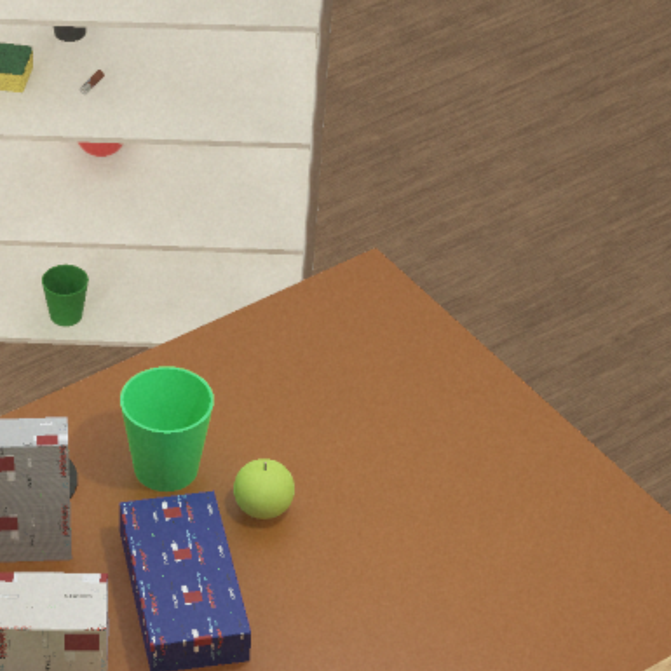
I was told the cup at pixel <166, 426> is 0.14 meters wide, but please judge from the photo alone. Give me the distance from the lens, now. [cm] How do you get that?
Physical size ≈ 7.8 cm
Opposite edges: (126, 428), (206, 428)
Size in the image = 206 − 126 = 80 px
Focal length ≈ 2240 px
Distance from the camera = focal length × physical size / size in the image = 2240 × 7.8 / 80 = 218.4 cm
